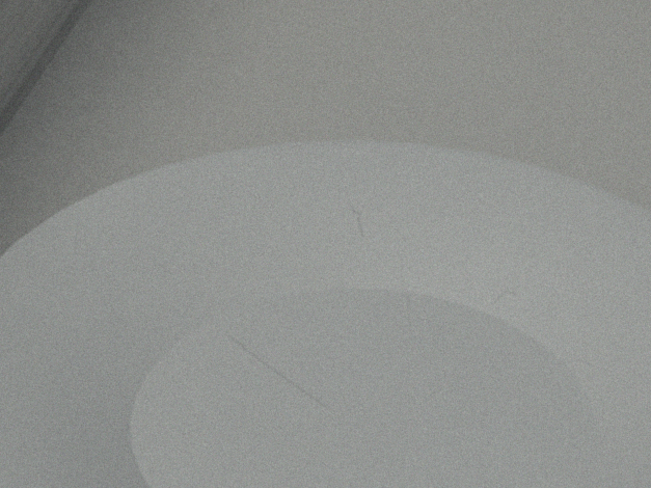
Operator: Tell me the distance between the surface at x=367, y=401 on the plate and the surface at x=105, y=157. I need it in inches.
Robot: 4.2
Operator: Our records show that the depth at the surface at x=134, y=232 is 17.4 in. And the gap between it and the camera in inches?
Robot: 17.4
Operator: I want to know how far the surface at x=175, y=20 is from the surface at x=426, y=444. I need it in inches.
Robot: 6.8
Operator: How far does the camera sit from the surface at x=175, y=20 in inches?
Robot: 21.4
